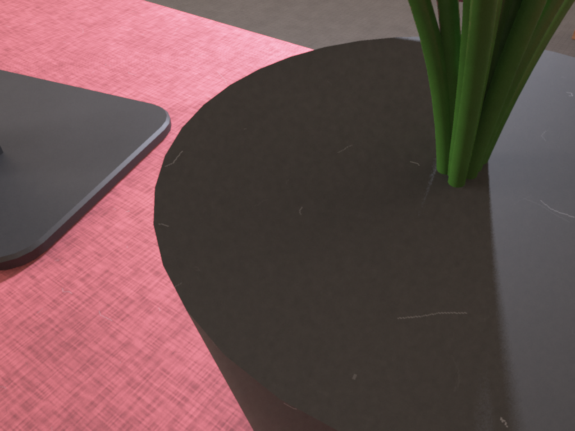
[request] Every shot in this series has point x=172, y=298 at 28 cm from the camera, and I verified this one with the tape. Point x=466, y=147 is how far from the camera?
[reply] 11.6 cm from the camera.
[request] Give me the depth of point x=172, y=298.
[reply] It's 28 cm away.
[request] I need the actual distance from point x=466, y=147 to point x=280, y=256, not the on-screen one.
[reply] 4.6 cm
